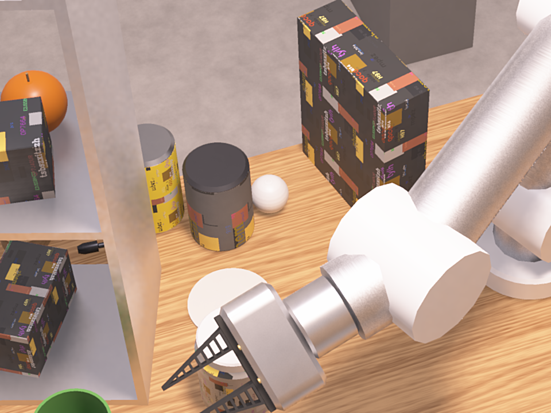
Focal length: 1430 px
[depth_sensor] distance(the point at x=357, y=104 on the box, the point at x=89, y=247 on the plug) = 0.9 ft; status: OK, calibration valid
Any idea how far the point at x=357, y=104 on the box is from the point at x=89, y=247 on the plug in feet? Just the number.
0.9
